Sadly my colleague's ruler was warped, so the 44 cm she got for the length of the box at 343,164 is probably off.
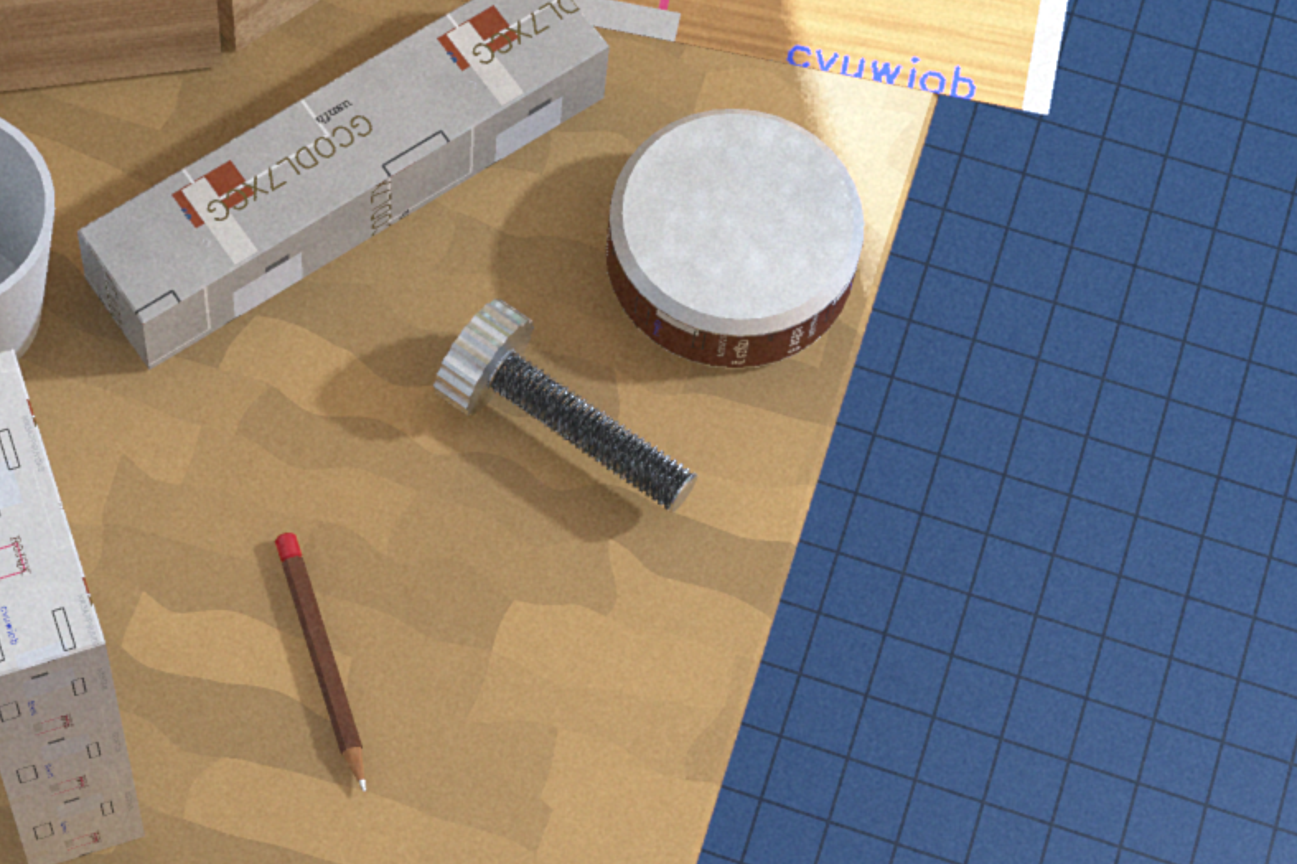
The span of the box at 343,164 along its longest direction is 19.3 cm.
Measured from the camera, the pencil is 119.4 cm away.
